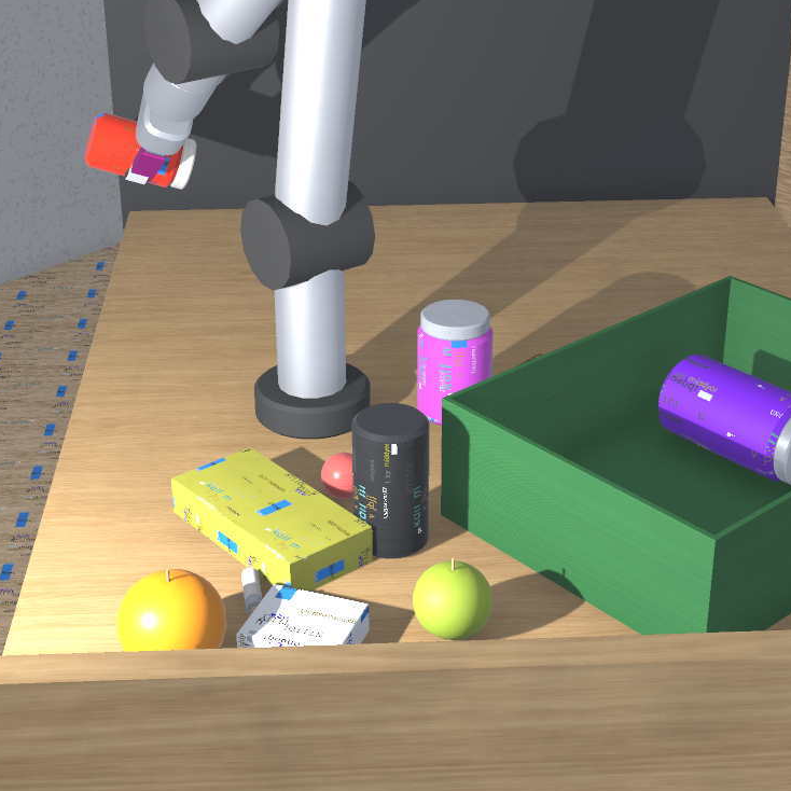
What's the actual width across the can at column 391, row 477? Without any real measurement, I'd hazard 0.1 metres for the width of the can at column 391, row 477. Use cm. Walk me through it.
Distance ≈ 133.6 cm
Edges: (352, 481), (428, 481)
Span in pixels = 428 − 352 = 76 px
Focal length ≈ 1570 px
True span = distance × span in pixels / focal length = 133.6 × 76 / 1570 = 6.5 cm
